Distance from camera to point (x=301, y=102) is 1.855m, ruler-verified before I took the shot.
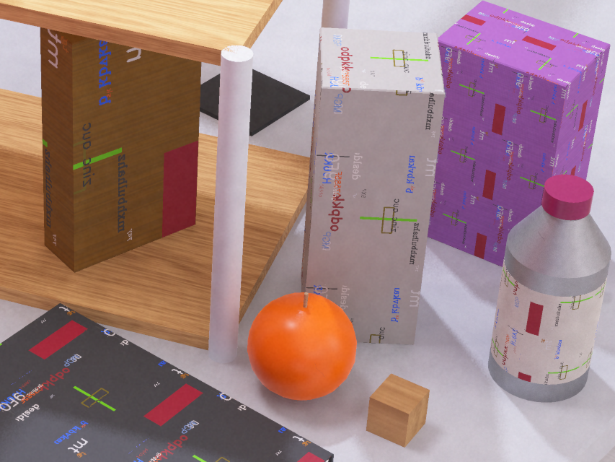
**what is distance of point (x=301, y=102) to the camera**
1.855m.

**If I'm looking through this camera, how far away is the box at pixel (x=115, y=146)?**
Roughly 1.551m.

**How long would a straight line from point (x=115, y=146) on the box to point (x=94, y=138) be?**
Roughly 0.026m.

